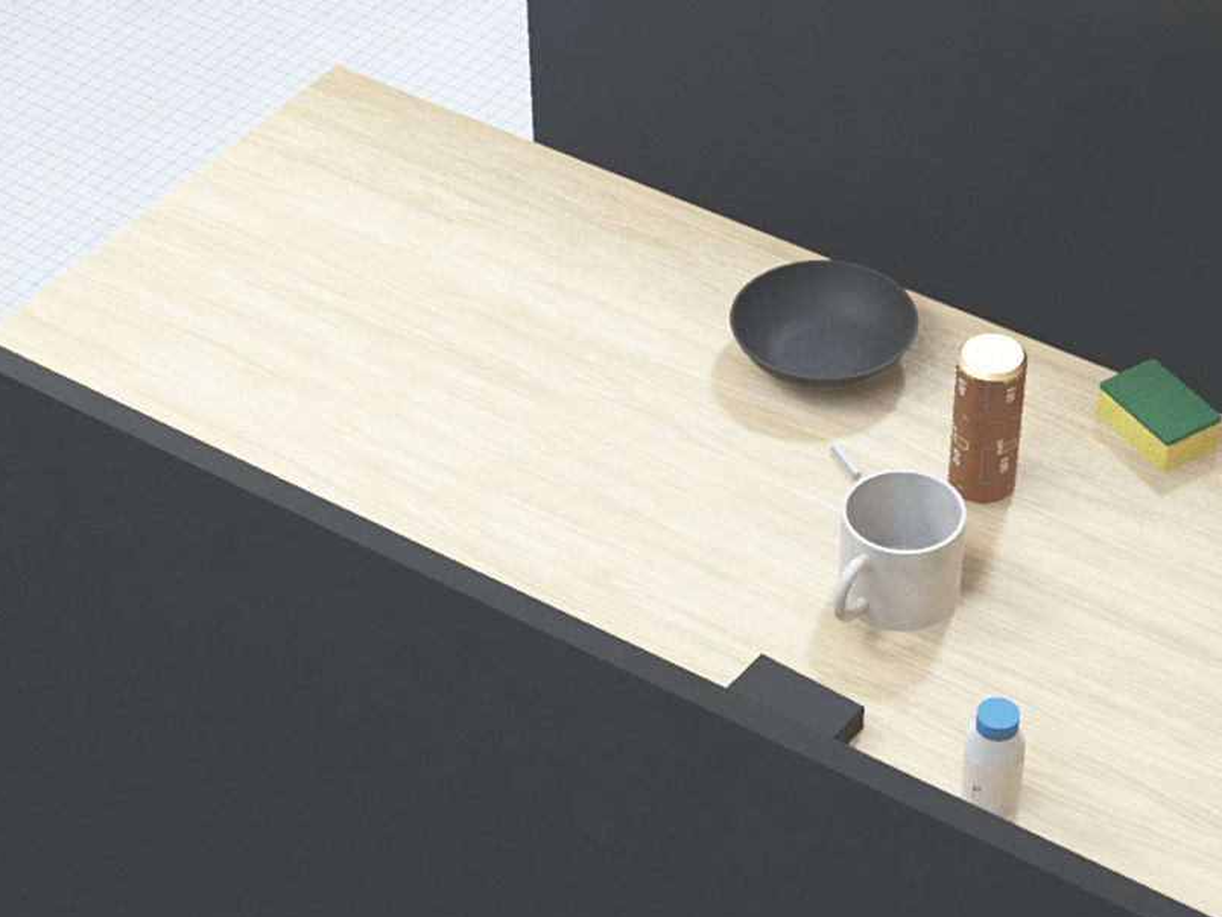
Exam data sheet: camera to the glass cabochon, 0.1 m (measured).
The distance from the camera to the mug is 2.26 m.
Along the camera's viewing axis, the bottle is 2.04 m out.
